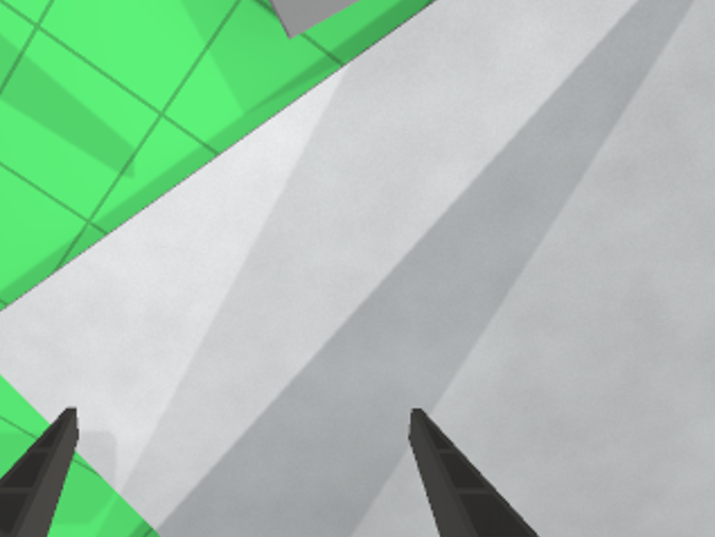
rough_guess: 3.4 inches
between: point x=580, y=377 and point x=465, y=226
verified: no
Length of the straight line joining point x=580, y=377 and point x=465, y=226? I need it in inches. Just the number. 2.9
